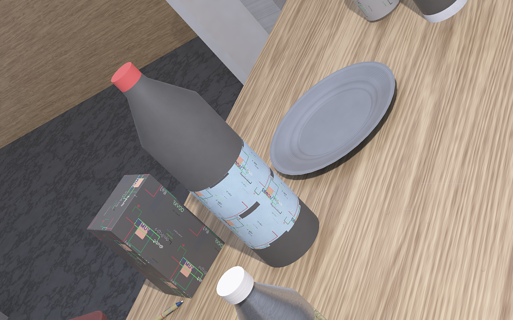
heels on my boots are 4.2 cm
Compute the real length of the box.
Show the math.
Depth ~ 102.5 cm
Opposite edges: (110, 195), (206, 273)
Size in the image = sqrt((206 - 110)**2 + (273 - 195)**2) = 124 px
Focal length ~ 760 px
Real size = depth * size in the image / focal length = 102.5 * 124 / 760 = 16.7 cm
